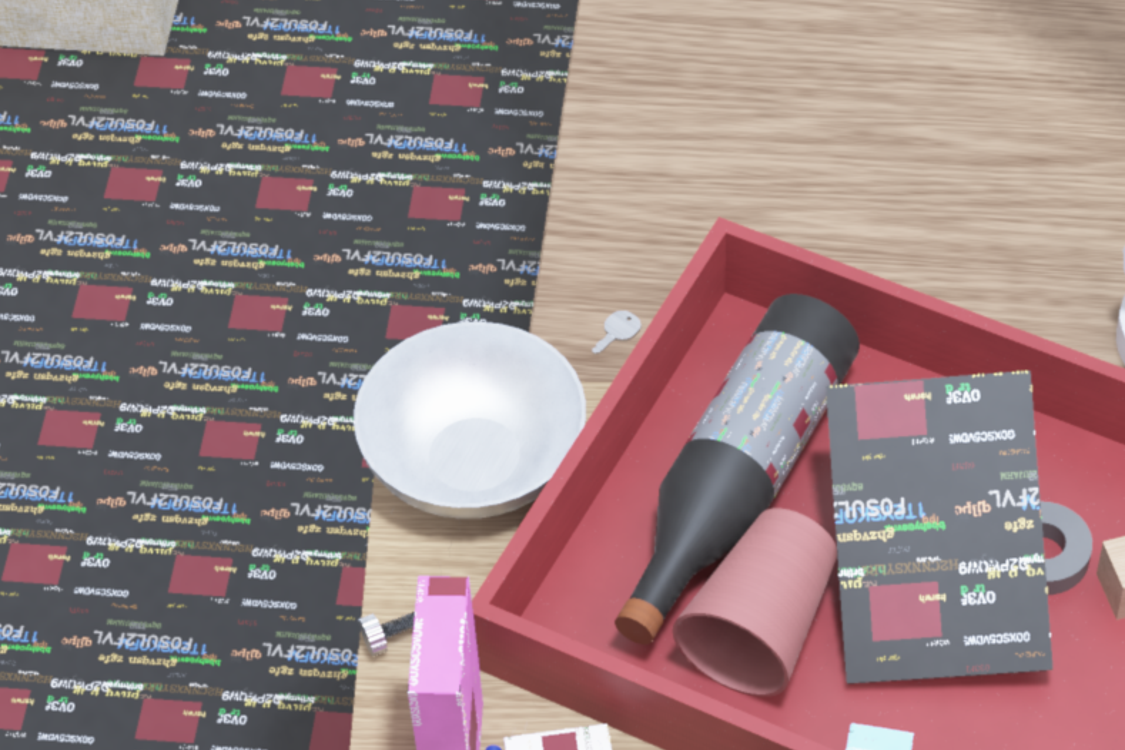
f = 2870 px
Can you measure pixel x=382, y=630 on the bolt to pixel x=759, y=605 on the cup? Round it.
0.3 m

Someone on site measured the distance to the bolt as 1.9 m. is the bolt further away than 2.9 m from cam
no

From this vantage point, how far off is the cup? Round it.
1.8 m

